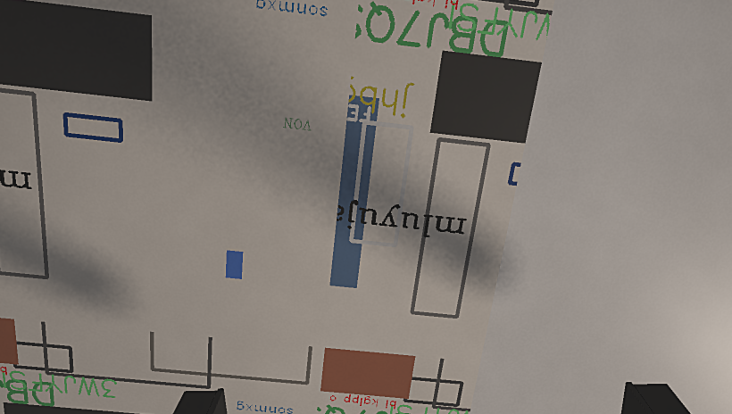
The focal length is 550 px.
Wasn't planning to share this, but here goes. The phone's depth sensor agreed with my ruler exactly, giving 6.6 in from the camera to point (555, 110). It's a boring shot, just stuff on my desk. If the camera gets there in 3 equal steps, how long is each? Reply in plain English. That comes to 2.2 in.
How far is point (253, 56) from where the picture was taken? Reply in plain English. 6.4 in from the camera.
